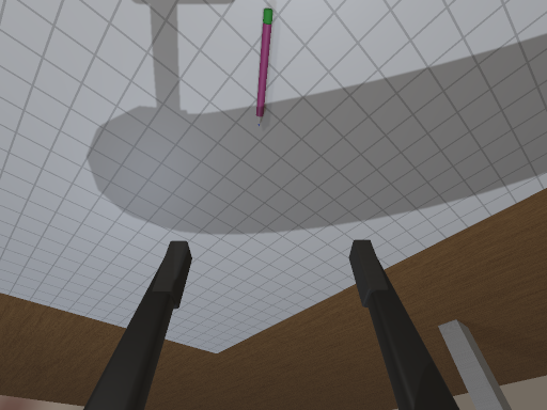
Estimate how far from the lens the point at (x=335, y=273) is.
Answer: Approximately 53cm.
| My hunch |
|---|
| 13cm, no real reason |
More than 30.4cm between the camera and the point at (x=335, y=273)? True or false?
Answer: True.
